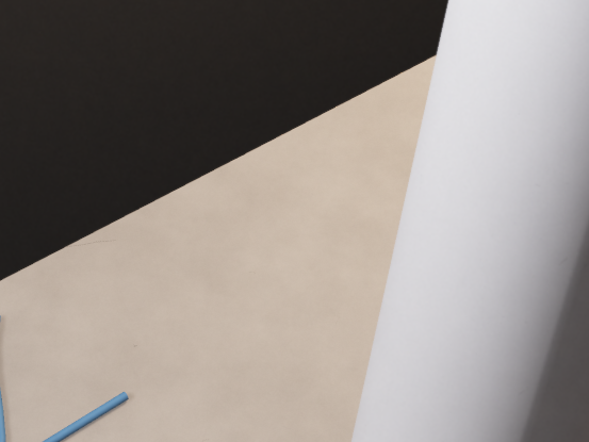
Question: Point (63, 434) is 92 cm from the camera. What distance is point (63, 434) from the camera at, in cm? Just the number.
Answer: 92

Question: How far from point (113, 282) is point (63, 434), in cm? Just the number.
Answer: 12

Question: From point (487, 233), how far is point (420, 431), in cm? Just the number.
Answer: 9

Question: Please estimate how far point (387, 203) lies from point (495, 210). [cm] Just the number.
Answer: 62

